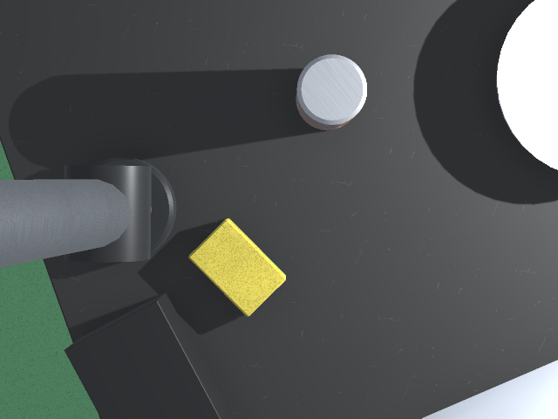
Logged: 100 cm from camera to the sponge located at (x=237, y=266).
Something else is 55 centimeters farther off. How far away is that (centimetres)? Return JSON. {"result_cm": 155}
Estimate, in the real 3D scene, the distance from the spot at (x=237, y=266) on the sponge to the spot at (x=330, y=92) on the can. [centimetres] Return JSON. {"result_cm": 20.8}
